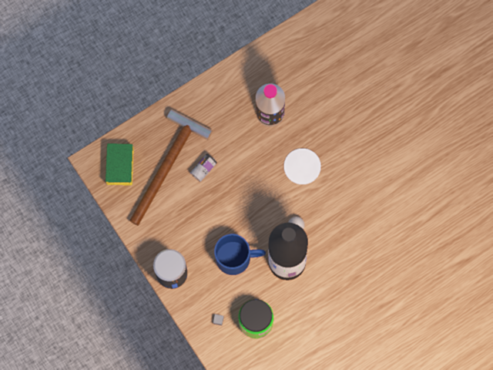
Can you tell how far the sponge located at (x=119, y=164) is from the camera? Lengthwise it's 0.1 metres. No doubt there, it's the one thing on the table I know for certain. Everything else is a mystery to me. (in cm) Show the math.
True size ~ 10.0 cm (from the question)
Opposite edges: (119, 143), (119, 184)
Size in the image = 184 - 143 = 41 px
Focal length ~ 1770 px
Depth = focal length * true size / size in the image = 1770 * 10.0 / 41 = 431.7 cm
